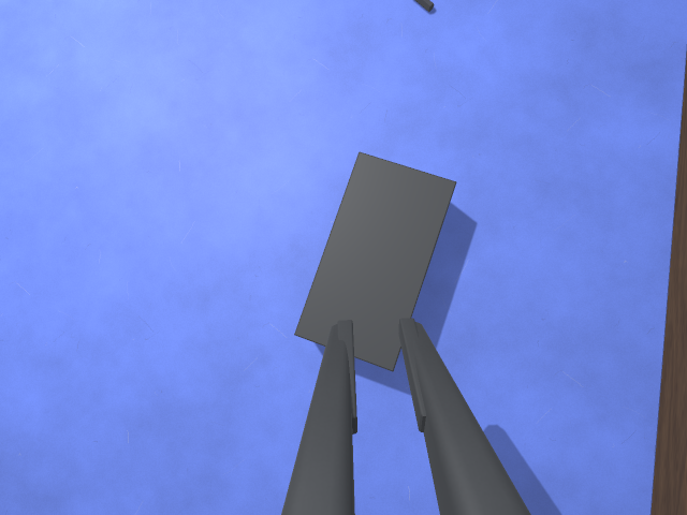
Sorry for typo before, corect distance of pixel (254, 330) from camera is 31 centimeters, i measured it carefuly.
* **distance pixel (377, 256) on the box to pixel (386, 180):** 6 centimeters
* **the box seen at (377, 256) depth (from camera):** 26 centimeters
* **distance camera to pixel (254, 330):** 31 centimeters
